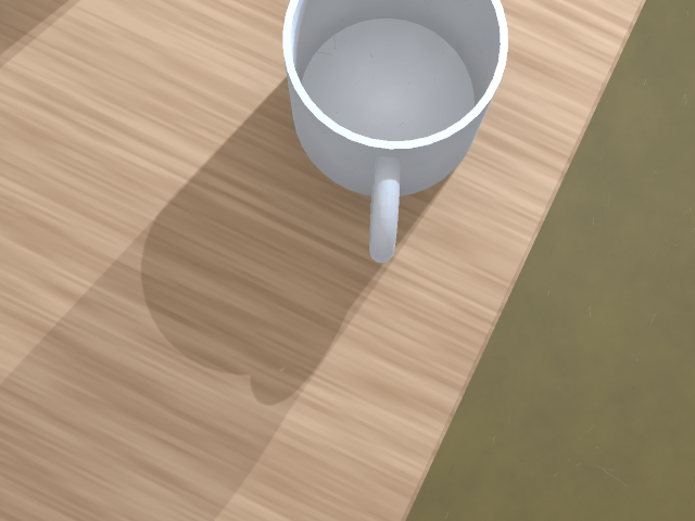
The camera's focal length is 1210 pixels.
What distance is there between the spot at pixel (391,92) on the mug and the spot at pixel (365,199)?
5 centimetres
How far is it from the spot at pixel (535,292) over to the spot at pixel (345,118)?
95.1 centimetres
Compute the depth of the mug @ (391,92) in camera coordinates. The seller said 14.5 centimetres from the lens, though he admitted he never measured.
55 centimetres
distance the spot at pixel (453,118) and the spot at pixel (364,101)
4.1 centimetres
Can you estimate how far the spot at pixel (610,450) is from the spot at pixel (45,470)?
102.2 centimetres
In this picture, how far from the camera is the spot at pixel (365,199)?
54.7 centimetres
